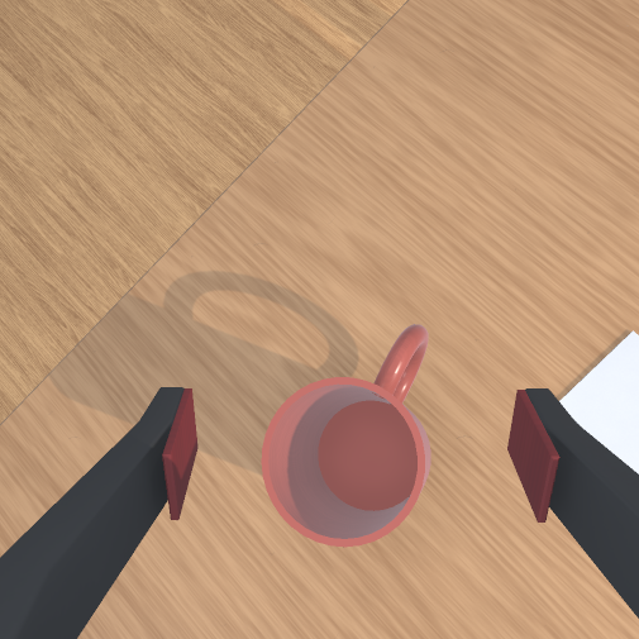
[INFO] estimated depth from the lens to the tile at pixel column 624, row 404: 34 centimeters
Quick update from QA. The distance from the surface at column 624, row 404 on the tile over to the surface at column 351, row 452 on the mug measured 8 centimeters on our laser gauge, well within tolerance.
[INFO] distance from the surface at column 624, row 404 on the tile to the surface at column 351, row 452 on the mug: 8 centimeters
